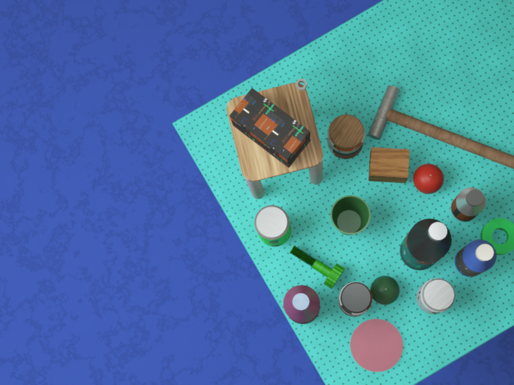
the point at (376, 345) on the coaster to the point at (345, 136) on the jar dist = 0.41m
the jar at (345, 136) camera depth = 1.77m
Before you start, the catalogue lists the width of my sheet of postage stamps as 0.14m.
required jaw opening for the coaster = 0.1m
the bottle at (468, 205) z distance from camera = 1.71m
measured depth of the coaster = 1.79m
